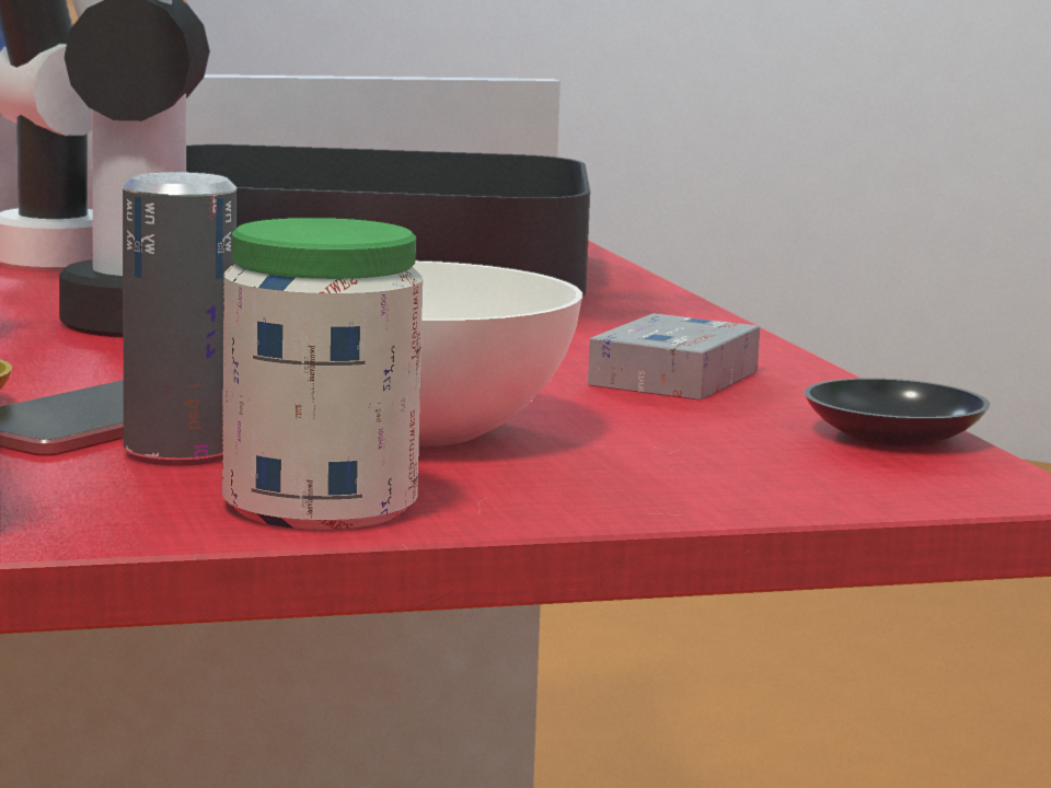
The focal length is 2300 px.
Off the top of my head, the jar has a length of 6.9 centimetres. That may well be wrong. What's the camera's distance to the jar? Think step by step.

Actual span ≈ 13.9 cm
Endpoints: (321, 529), (323, 218)
Apparent span = √((323 - 321)² + (529 - 218)²) = 311 px
Depth = focal length × actual span / apparent span = 2300 × 13.9 / 311 = 102.8 cm
